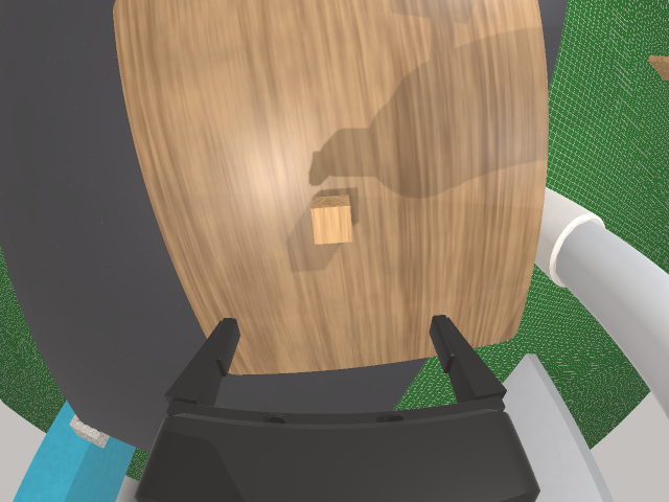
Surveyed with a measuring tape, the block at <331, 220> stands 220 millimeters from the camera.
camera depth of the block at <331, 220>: 220 millimeters
